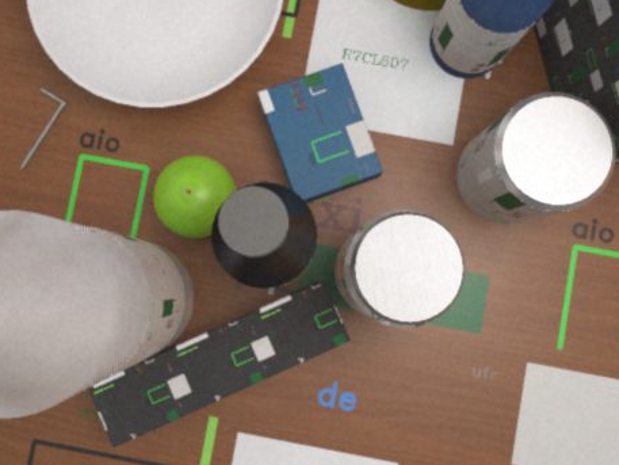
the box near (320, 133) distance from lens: 50.7 centimeters
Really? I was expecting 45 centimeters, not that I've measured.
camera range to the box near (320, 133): 50.7 centimeters
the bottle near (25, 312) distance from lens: 25.3 centimeters
